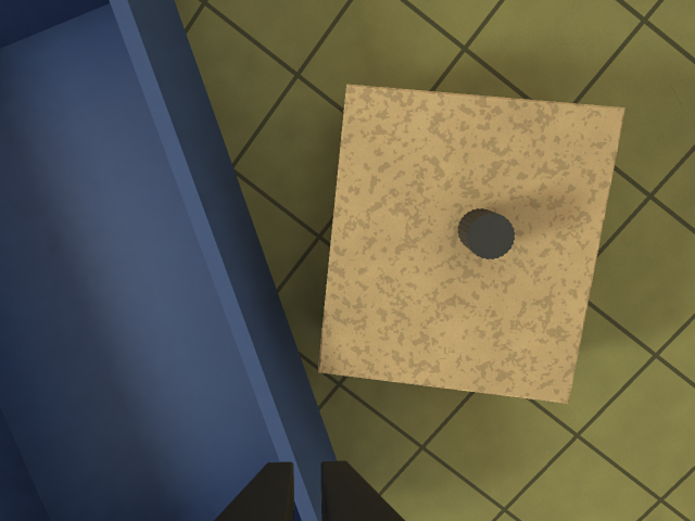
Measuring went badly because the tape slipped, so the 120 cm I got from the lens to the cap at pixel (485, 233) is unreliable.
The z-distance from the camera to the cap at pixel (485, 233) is 20 cm.
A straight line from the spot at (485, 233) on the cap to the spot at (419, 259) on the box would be 3 cm long.
